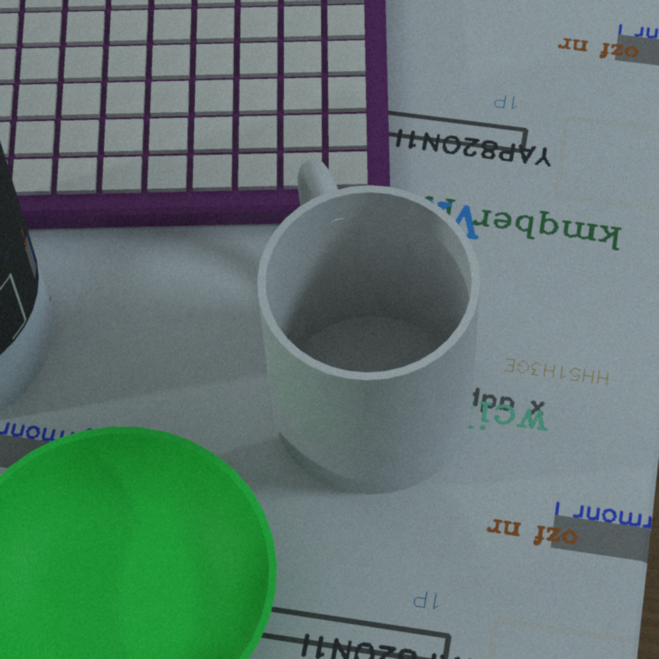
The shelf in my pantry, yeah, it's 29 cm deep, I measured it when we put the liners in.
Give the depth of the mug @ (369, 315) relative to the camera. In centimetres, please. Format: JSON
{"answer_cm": 86.9}
